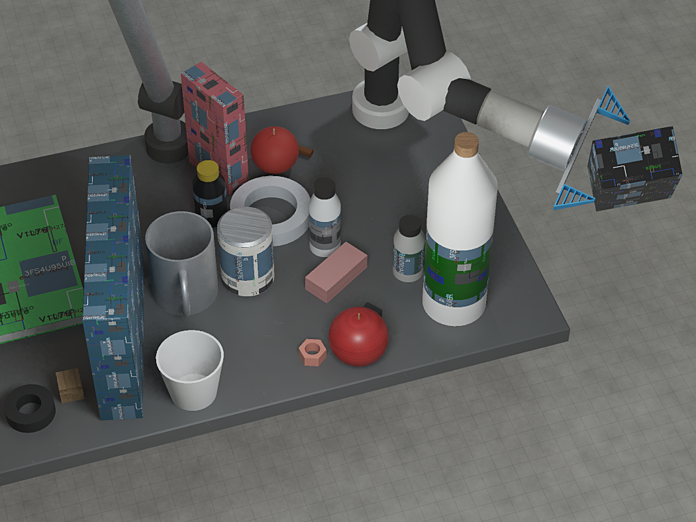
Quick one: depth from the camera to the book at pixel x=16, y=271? About 2.32 m.
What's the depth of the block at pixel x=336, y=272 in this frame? About 2.3 m.
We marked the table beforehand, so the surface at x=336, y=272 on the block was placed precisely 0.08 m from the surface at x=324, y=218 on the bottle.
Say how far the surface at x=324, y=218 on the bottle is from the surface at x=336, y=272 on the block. 0.08 m.
